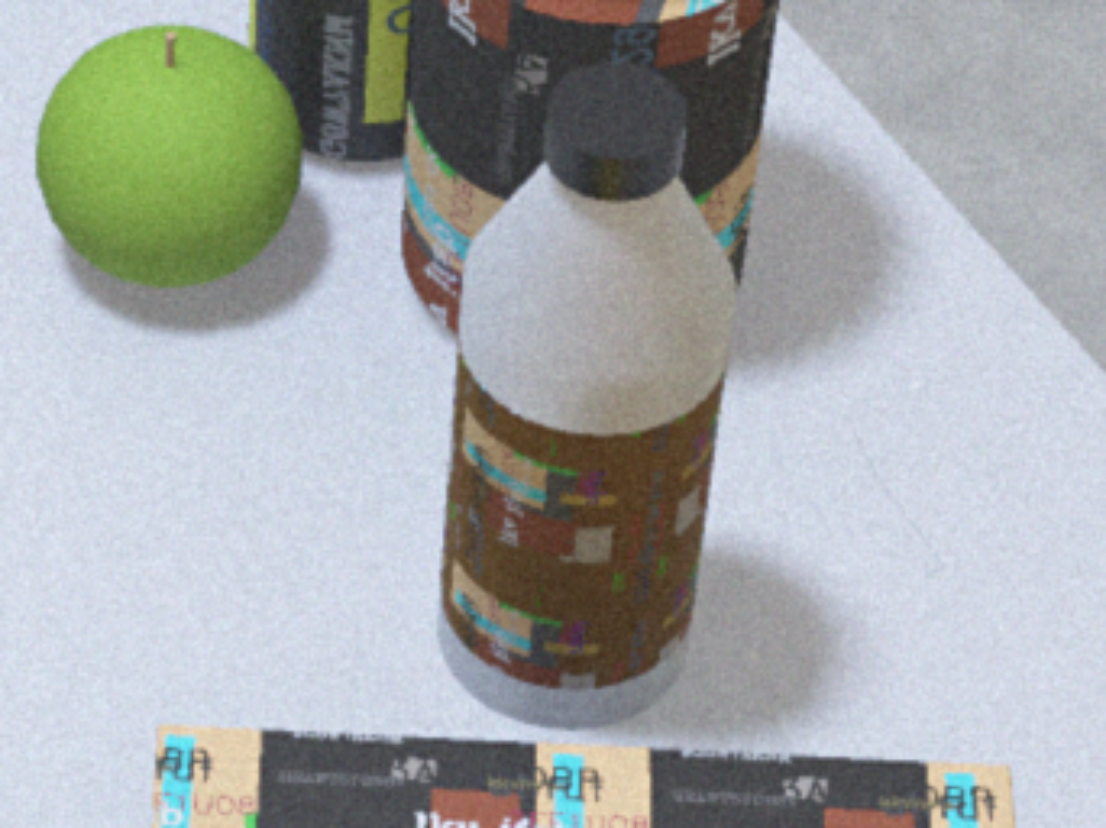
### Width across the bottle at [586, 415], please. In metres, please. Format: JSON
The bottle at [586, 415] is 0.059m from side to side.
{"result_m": 0.059}

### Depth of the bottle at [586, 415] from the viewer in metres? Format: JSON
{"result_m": 1.025}

